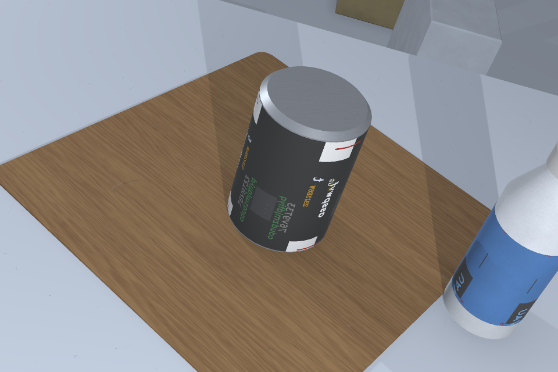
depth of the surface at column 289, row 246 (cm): 54.5
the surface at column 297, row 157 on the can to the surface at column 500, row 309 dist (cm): 16.8
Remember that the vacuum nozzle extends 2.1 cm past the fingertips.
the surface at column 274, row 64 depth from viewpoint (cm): 71.9
